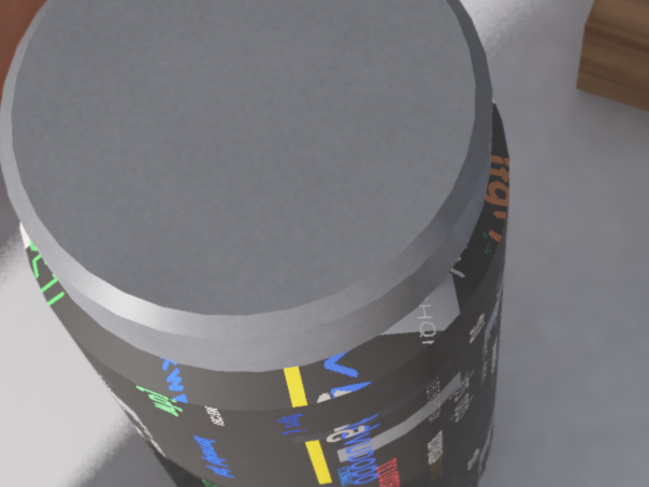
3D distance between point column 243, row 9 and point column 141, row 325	39 mm
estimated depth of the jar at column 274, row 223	166 mm
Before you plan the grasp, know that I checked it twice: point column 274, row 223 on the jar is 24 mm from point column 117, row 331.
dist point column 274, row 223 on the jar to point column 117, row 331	24 mm
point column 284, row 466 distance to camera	210 mm
